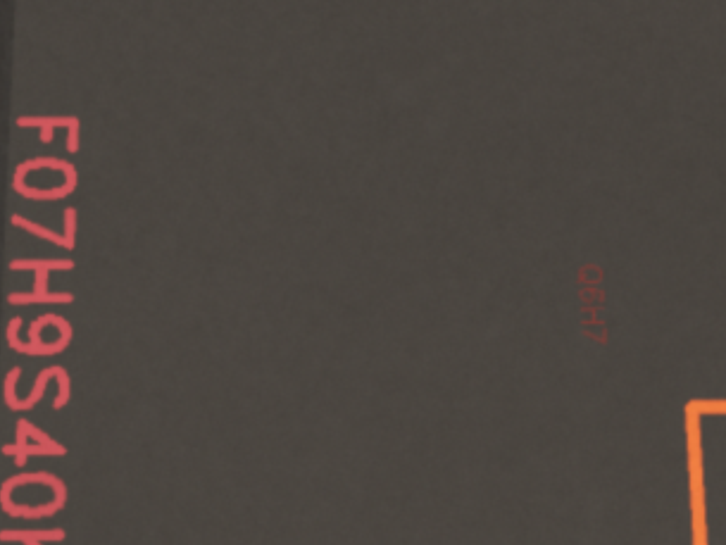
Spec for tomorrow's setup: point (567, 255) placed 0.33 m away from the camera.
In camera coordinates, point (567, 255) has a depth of 0.13 m.
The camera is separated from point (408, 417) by 0.126 m.
